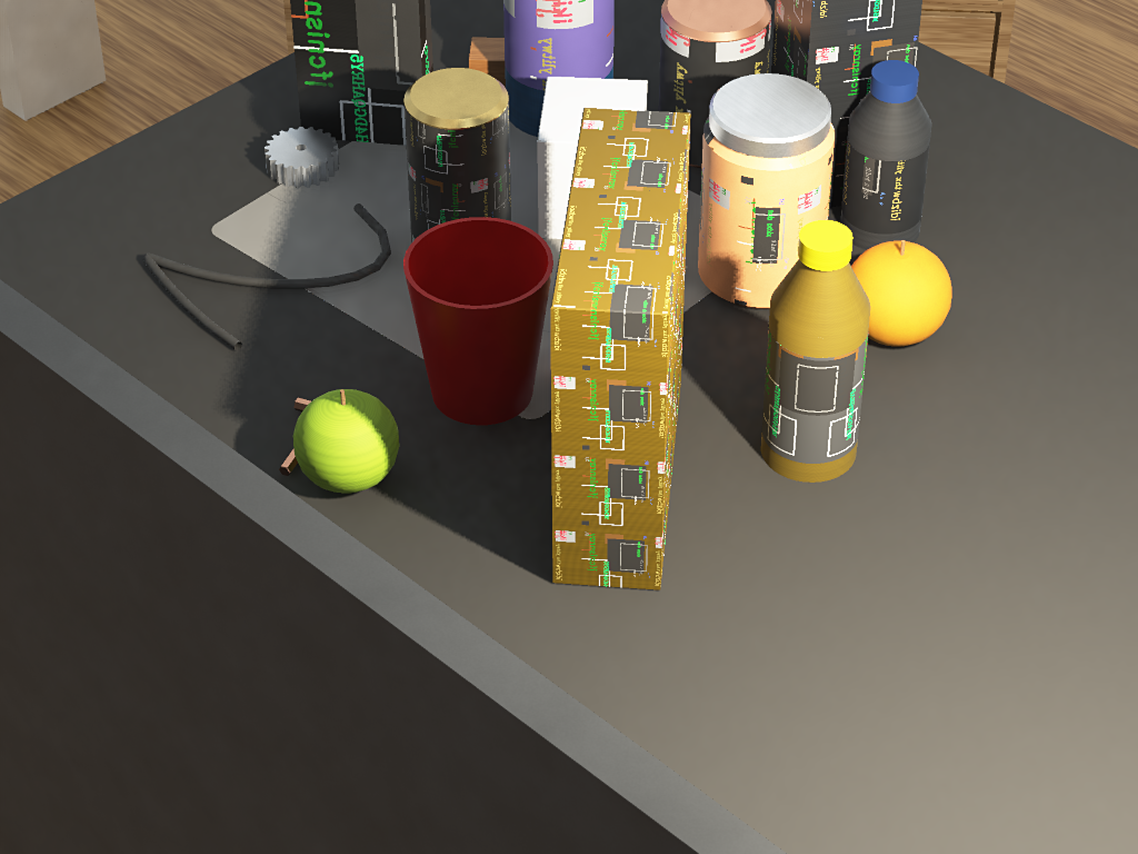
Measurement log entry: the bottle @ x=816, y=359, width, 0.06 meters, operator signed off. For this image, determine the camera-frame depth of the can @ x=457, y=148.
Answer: 1.68 meters
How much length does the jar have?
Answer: 0.16 meters
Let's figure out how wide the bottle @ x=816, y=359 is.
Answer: 0.06 meters
